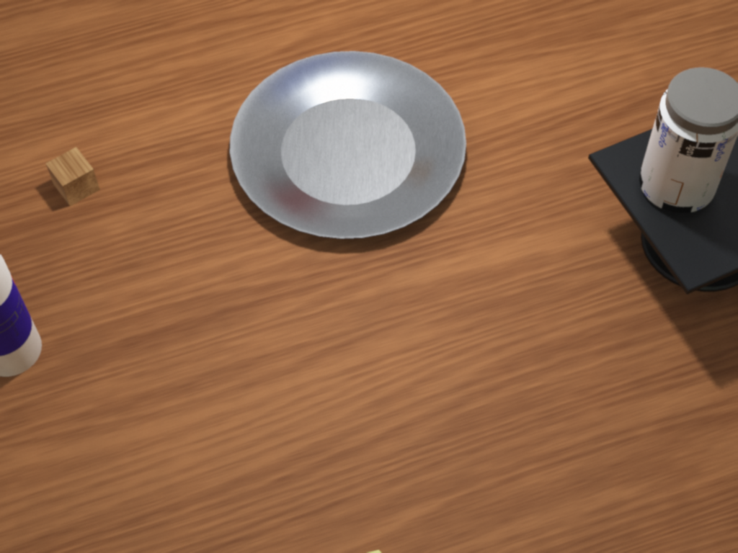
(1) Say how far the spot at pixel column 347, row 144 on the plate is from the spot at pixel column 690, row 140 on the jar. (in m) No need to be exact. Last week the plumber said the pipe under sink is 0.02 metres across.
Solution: 0.4 metres.
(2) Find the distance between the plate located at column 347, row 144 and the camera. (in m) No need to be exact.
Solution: 1.34 metres.
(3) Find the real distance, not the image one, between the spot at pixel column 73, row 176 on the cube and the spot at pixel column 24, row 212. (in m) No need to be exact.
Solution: 0.07 metres.
